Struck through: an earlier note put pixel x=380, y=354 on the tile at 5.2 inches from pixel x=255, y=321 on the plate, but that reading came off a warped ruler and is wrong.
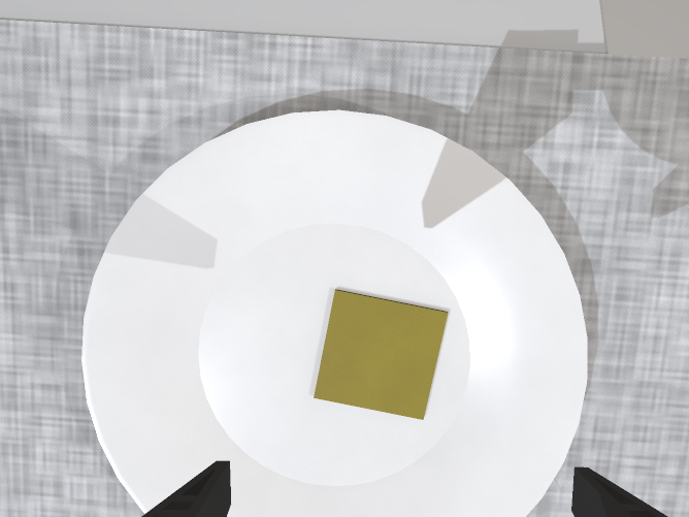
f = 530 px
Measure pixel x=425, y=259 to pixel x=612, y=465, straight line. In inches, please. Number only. 5.7
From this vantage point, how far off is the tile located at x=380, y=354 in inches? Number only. 10.2
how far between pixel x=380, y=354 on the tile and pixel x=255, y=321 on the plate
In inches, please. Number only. 2.5
